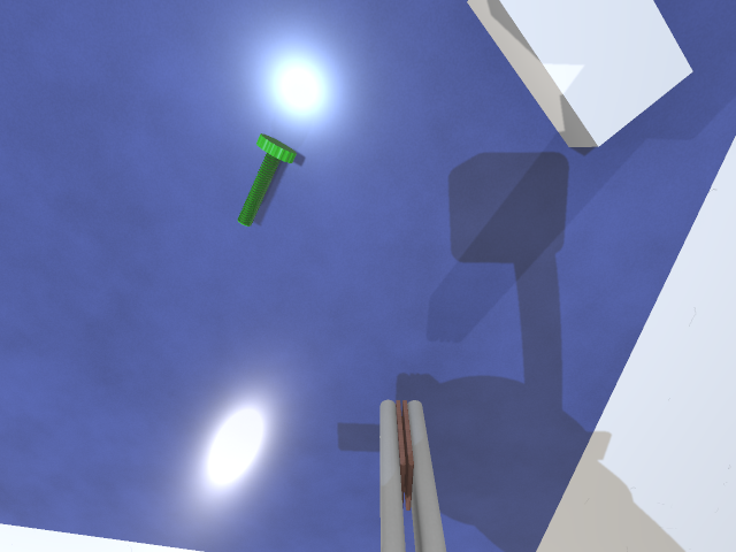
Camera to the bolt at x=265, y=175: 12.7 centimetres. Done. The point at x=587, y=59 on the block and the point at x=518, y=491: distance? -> Around 21.1 centimetres
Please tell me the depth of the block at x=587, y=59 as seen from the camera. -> Around 10 centimetres
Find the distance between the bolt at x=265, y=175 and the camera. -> 12.7 centimetres
